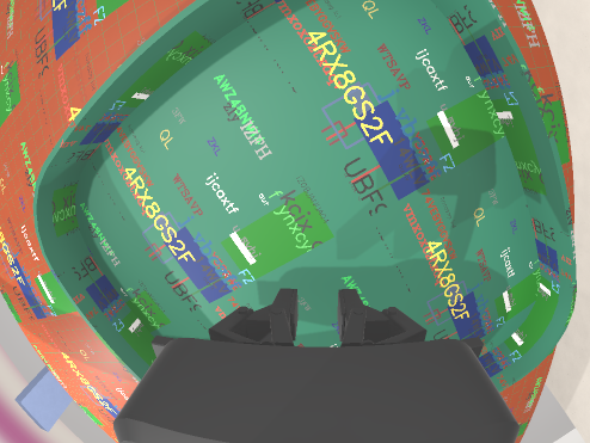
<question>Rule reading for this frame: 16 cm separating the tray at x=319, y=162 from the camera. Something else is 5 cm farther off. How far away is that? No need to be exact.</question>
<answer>21 cm</answer>
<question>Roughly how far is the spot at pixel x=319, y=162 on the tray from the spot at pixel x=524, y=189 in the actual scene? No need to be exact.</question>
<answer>15 cm</answer>
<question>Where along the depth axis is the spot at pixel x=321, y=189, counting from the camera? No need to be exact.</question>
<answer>16 cm</answer>
